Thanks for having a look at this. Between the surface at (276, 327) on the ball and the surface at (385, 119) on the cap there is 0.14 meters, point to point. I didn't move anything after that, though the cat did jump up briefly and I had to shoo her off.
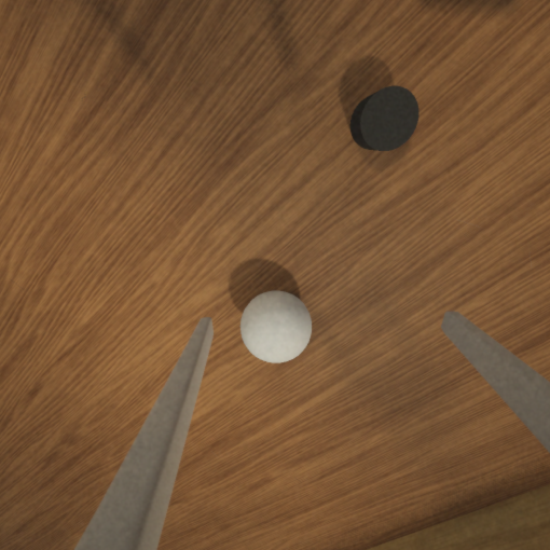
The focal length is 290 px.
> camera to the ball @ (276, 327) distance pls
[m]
0.195
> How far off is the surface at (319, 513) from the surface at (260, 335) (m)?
0.345
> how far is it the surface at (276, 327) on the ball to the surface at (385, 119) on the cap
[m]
0.14
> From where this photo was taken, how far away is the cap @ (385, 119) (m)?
0.161
